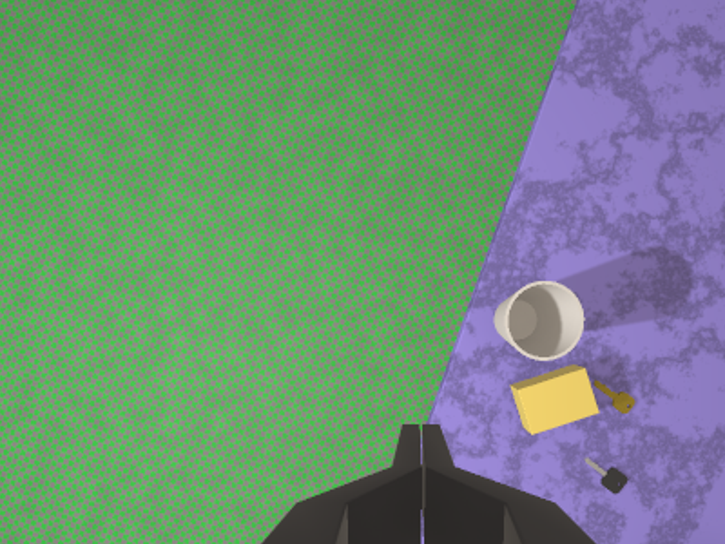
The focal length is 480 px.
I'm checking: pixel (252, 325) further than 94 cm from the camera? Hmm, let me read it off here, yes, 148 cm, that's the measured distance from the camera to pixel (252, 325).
Yes
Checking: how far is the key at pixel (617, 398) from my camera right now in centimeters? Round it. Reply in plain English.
The distance from the camera to the key at pixel (617, 398) is 52 cm.
